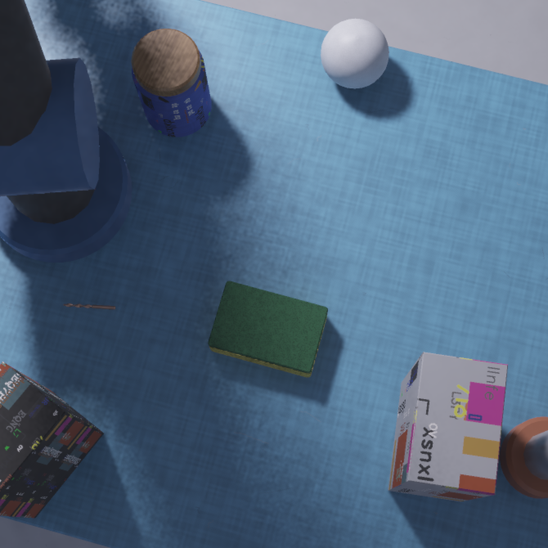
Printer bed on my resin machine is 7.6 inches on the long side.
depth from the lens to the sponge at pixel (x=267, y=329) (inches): 36.3
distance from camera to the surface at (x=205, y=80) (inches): 37.1
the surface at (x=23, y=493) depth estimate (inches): 32.3
